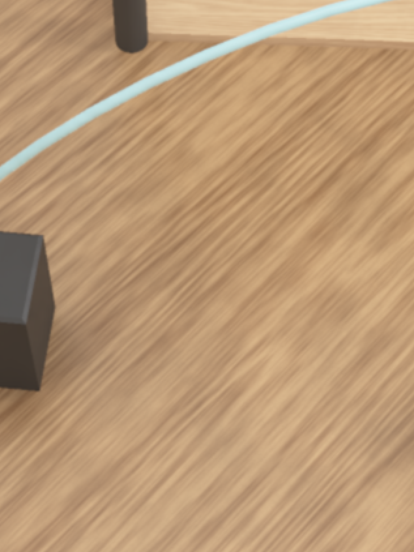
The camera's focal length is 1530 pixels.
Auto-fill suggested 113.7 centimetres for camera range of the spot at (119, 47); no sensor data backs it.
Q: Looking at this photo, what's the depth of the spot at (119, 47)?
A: 93 centimetres
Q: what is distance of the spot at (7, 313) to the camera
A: 75.2 centimetres
